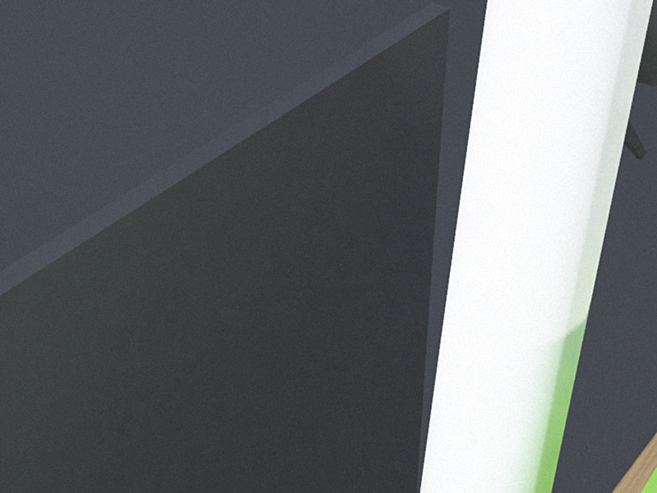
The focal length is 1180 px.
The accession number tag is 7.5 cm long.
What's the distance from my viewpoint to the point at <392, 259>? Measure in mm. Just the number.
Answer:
1221
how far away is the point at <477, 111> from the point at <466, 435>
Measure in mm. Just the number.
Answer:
116
